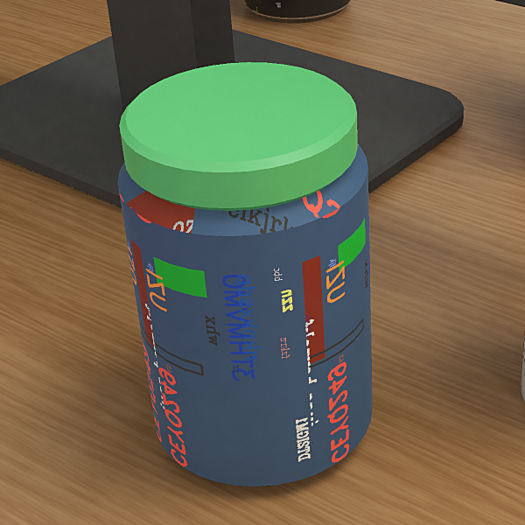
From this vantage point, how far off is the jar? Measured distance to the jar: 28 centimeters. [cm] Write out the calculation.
Depth ≈ 28.0 cm (your figure)
So the depth is 28.0 cm.
